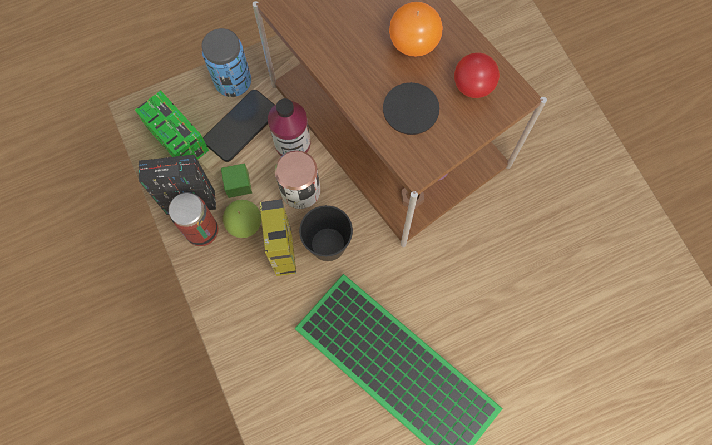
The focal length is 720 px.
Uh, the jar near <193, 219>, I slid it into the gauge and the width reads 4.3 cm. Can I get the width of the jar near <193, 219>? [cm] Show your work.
Physical size: about 4.3 cm (your figure)
So the width is 4.3 cm.
